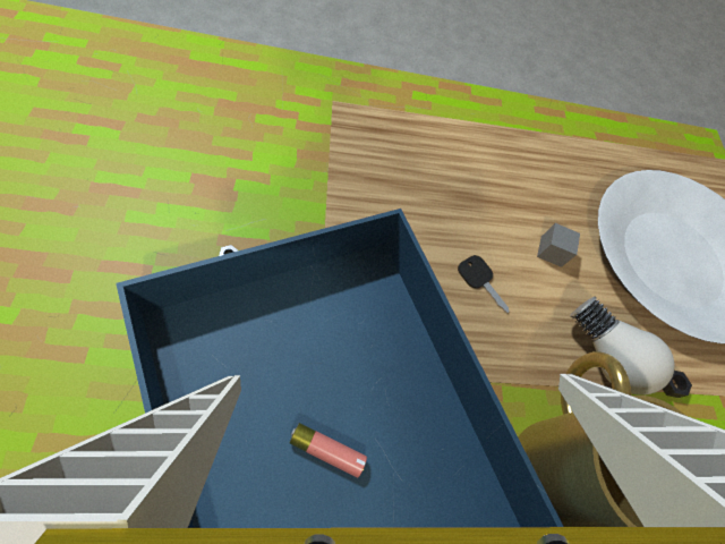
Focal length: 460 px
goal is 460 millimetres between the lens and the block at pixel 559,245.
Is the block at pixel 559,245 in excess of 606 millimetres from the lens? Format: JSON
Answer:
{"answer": false}
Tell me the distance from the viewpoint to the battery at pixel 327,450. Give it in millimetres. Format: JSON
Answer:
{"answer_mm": 293}
